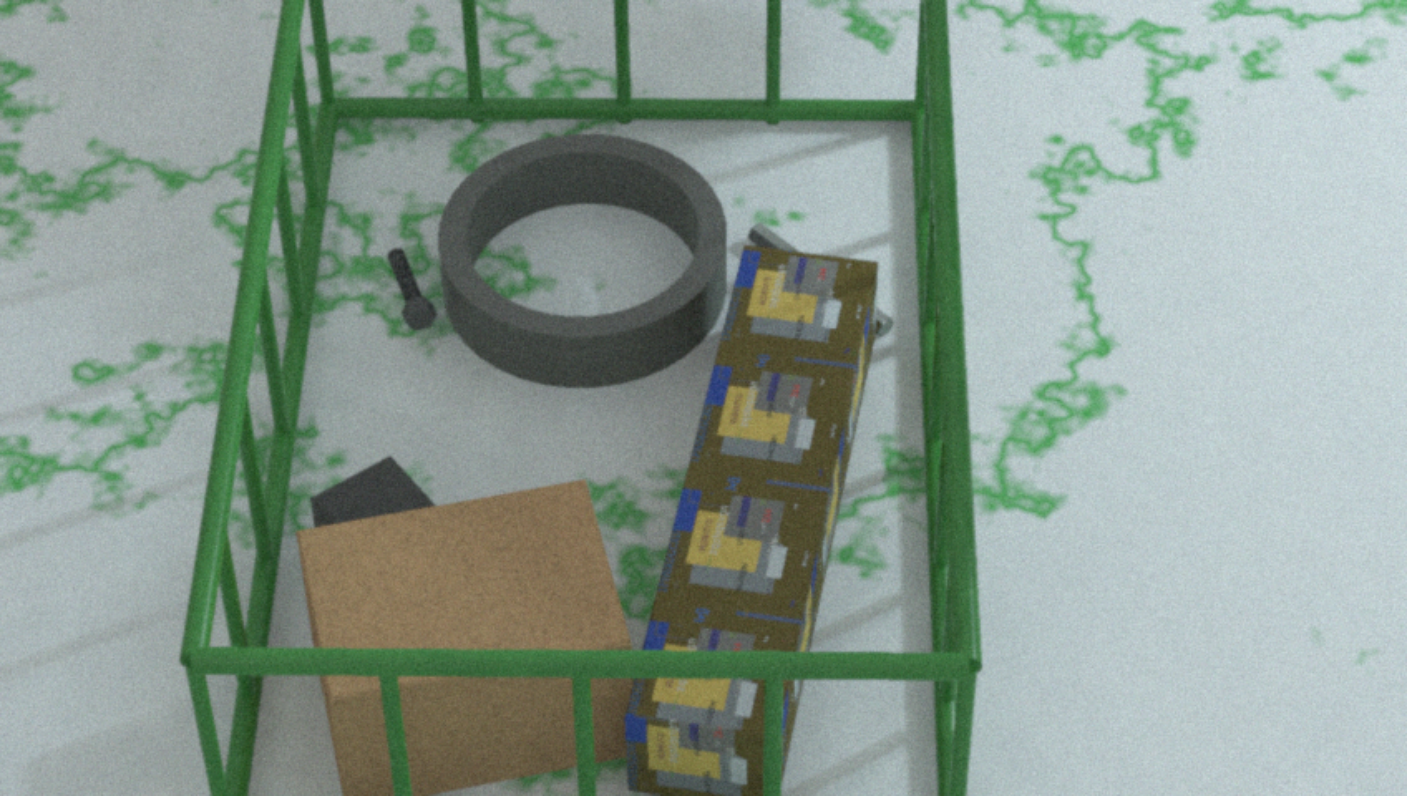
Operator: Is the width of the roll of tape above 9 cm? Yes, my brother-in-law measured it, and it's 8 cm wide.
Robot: No
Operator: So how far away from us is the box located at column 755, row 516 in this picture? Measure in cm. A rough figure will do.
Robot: About 85 cm
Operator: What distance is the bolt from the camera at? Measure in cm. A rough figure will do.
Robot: About 93 cm
